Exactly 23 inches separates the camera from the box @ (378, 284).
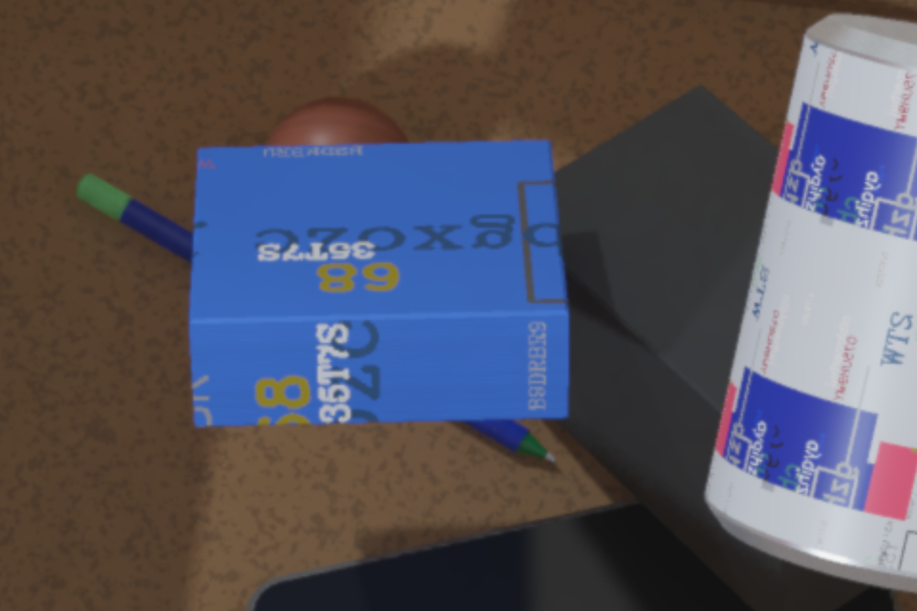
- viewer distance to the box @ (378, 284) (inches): 23
